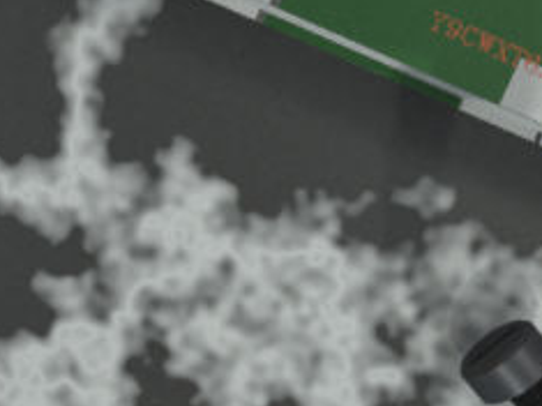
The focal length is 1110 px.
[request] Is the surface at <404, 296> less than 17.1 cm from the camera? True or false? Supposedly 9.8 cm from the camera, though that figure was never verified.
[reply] False.
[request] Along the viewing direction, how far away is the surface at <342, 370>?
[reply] 20.3 cm.
